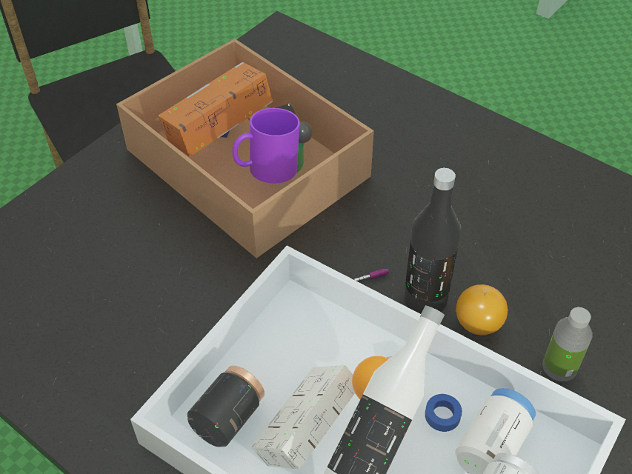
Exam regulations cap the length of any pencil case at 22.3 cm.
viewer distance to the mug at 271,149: 151 cm
